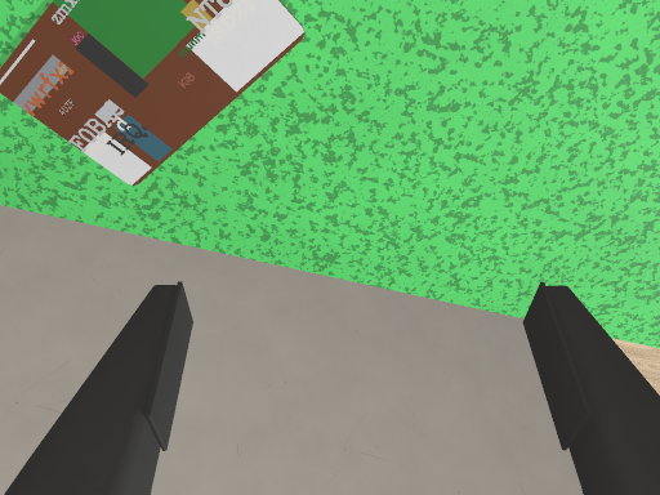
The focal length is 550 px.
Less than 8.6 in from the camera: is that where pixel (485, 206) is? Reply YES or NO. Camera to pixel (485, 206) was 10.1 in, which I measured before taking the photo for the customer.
NO.
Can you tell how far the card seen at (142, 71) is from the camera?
8.2 in.
